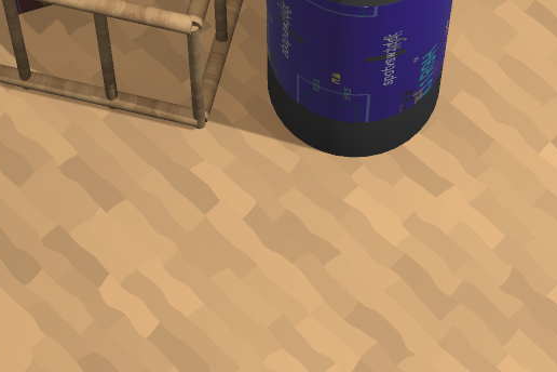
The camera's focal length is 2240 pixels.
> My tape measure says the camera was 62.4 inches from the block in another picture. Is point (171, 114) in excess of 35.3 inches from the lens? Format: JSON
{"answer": true}
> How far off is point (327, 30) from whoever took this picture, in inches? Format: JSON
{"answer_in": 39.6}
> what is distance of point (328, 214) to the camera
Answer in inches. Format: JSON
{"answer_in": 43.6}
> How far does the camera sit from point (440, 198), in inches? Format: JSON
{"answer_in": 43.8}
